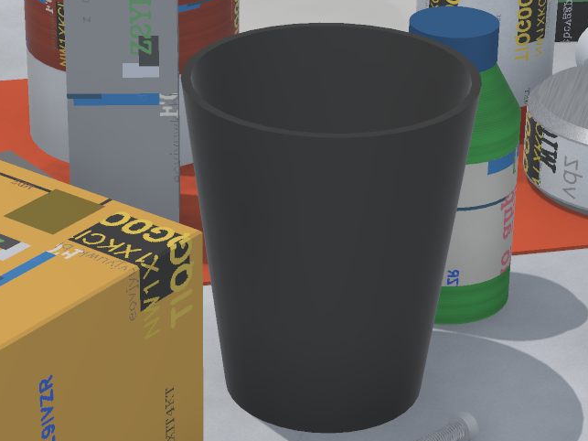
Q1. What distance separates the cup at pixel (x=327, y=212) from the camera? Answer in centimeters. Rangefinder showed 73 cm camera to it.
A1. Based on your figure, 73 cm.

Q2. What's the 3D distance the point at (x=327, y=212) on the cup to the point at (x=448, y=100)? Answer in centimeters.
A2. I get 9 cm.

